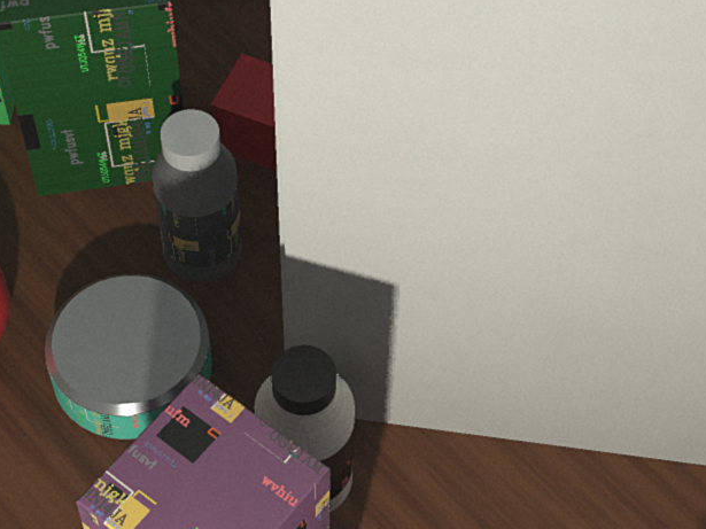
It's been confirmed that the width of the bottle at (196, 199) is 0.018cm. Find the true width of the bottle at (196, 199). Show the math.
0.018cm can't be right, so I'll go by the picture.
Depth ≈ 84.0 cm
Edges: (155, 200), (237, 191)
Span in pixels = sqrt((237 - 155)^2 + (200 - 191)^2) = 82 px
Focal length ≈ 1600 px
Real span = depth * span in pixels / focal length = 84.0 * 82 / 1600 = 4.3 cm
